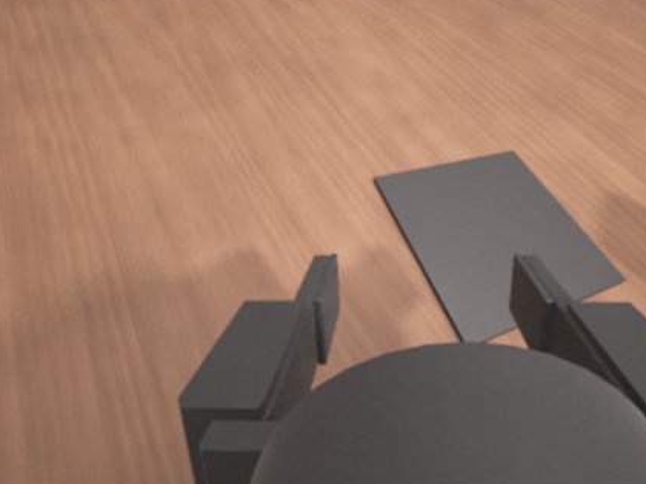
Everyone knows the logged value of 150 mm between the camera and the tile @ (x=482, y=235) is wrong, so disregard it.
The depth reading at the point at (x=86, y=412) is 150 mm.
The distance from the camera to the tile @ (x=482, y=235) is 193 mm.
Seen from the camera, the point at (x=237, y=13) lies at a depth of 313 mm.
